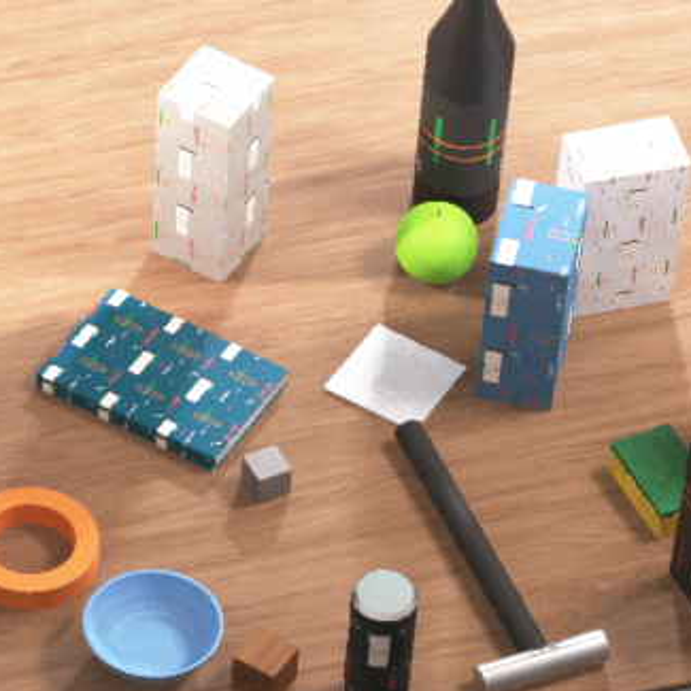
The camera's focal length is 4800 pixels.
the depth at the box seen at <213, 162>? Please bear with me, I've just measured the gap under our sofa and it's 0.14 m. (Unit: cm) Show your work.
Actual size ≈ 9.9 cm
Edge pixels: (156, 160), (268, 167)
Apparent size = √((268 − 156)² + (167 − 160)²) = 112 px
Depth = focal length × actual size ÷ apparent size = 4800 × 9.9 ÷ 112 = 424.3 cm
